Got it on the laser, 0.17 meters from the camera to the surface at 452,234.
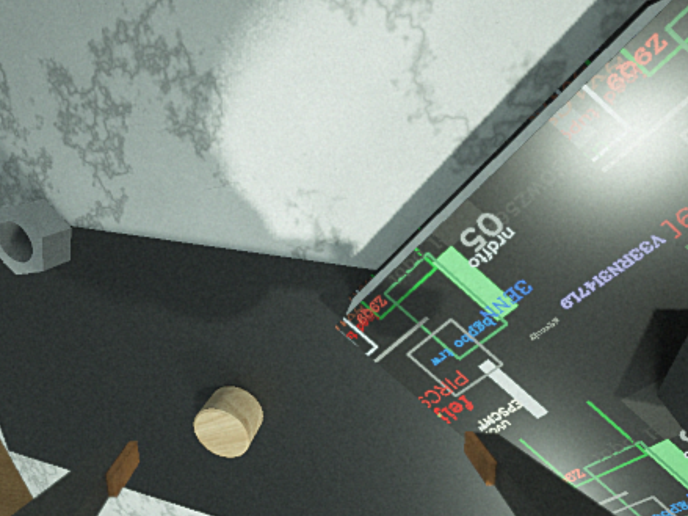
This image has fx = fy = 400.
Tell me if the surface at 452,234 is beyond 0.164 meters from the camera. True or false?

True

